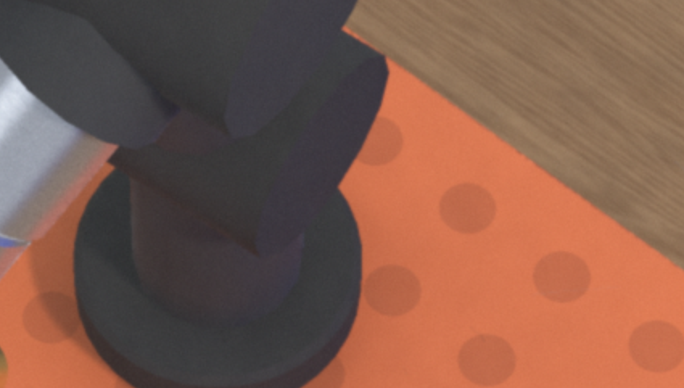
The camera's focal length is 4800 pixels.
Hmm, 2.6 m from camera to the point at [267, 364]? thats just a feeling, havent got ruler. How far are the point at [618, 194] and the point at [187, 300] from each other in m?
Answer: 1.11 m.
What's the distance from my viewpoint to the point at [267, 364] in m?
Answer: 2.27 m.
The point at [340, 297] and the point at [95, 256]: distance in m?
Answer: 0.12 m.
